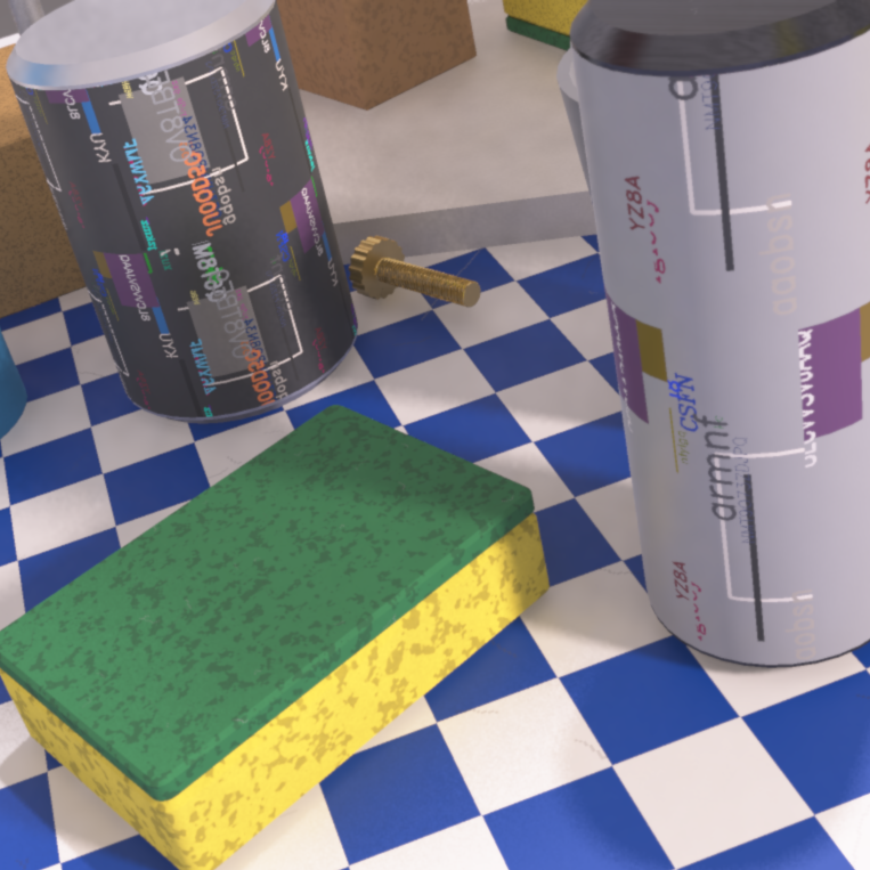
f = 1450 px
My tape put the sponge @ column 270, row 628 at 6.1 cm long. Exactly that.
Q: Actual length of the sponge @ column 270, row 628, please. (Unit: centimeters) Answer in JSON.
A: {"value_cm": 6.1}
